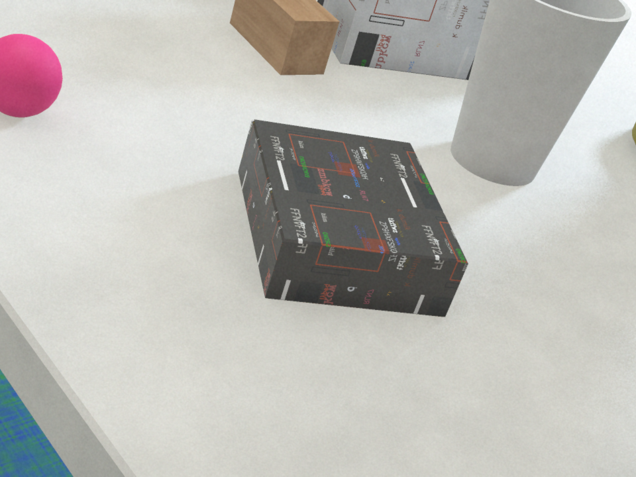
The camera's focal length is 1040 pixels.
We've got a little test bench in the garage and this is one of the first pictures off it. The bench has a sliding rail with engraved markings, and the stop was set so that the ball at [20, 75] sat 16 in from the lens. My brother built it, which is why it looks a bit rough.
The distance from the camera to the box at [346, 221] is 14.9 in.
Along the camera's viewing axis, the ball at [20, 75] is 16 in out.
